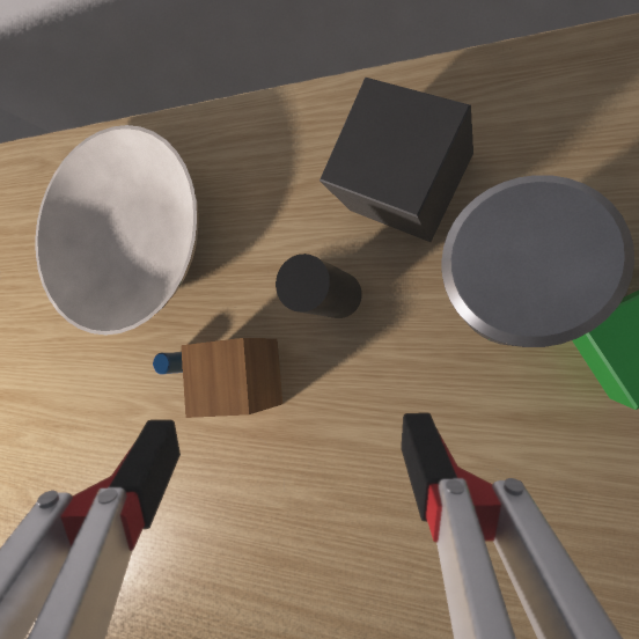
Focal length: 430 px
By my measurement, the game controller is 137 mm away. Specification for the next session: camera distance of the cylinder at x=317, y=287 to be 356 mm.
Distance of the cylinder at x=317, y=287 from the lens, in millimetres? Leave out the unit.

247

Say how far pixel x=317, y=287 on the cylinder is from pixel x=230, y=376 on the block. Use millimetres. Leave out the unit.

90

